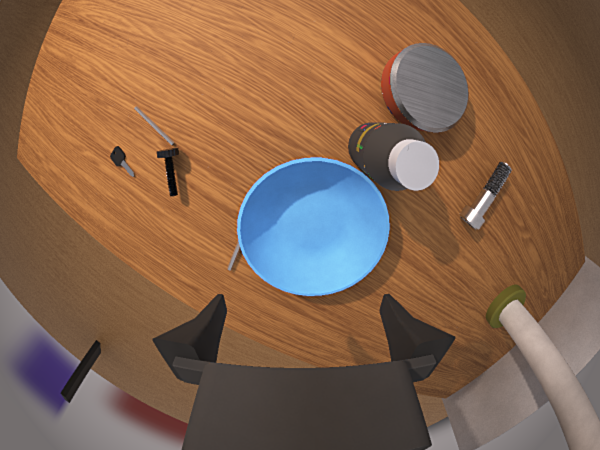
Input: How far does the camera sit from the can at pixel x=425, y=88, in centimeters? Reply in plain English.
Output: Approximately 16.7cm.
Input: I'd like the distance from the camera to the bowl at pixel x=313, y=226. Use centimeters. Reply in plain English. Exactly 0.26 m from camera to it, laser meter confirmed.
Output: 26cm, going by the figure you gave.
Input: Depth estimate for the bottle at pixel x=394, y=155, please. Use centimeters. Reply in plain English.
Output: It's 13.5cm away.
